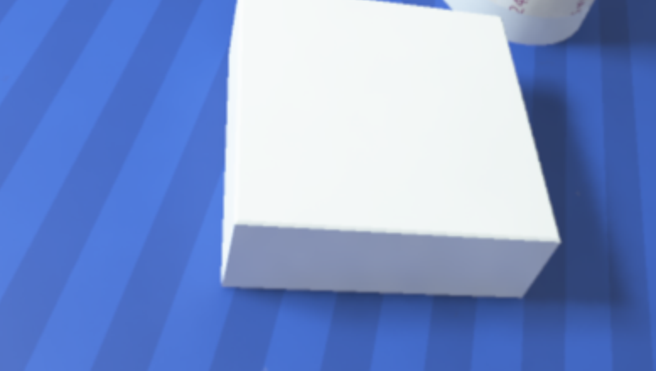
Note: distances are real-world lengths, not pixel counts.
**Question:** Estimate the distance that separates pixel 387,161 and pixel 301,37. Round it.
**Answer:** 2 inches

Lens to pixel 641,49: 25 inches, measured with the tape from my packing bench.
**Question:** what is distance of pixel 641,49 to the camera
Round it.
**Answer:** 25 inches

